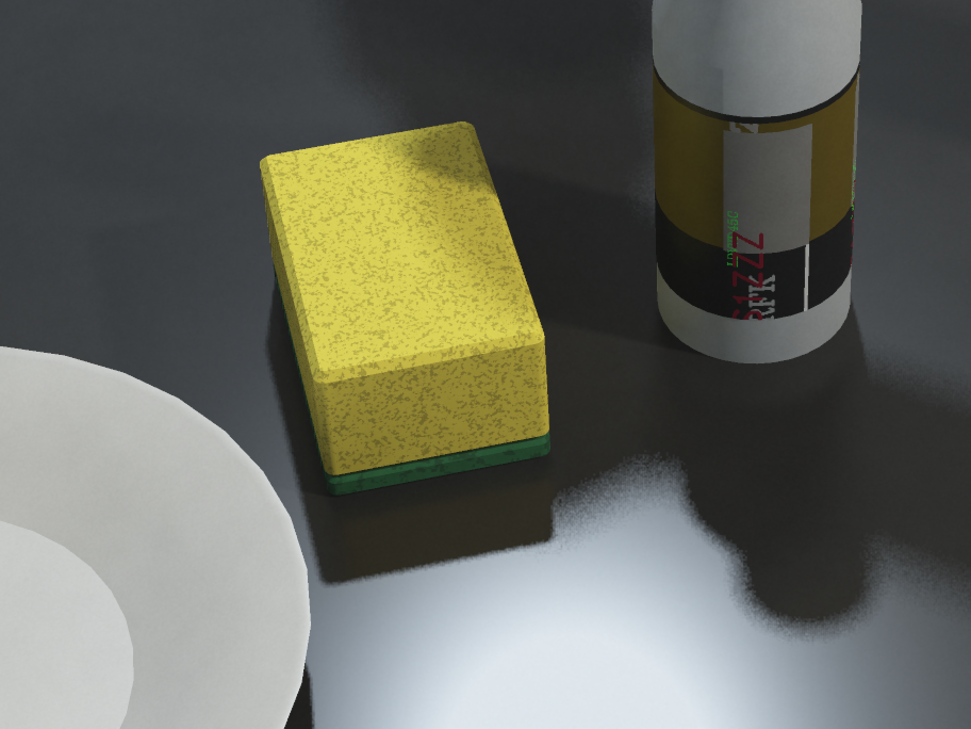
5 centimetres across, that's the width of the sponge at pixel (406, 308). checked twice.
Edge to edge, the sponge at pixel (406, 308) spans 5 centimetres.
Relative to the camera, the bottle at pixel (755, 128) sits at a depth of 59 centimetres.
